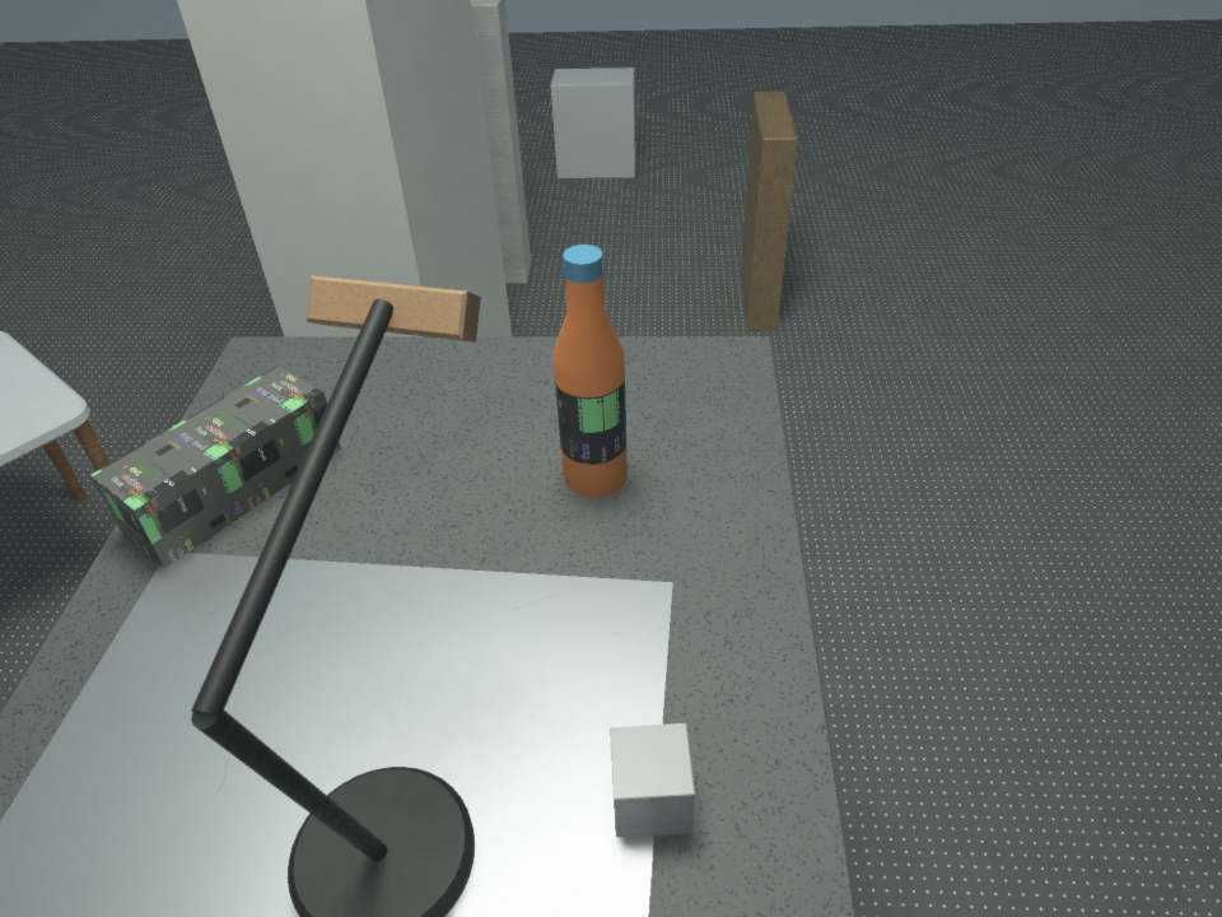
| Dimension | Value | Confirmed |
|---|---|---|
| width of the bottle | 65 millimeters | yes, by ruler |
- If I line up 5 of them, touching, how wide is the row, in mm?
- 325 millimetres
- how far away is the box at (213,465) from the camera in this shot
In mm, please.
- about 887 millimetres
